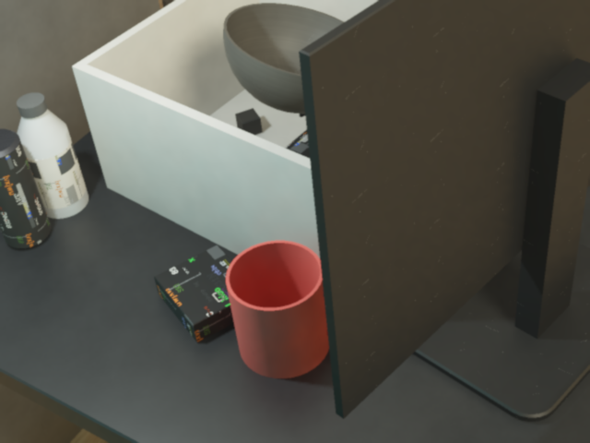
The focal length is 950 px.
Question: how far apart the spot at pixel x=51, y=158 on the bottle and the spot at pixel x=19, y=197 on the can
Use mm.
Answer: roughly 58 mm

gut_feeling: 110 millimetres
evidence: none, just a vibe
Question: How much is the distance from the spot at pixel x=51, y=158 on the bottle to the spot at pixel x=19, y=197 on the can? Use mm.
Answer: I get 58 mm.

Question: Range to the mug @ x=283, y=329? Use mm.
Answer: 849 mm or so.

